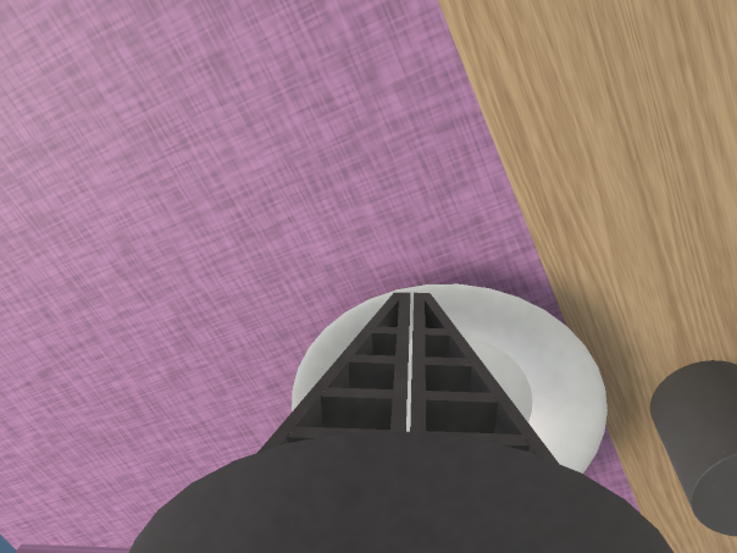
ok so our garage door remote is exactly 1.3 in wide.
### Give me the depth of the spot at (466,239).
Roughly 11.1 in

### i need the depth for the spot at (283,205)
Roughly 11.3 in

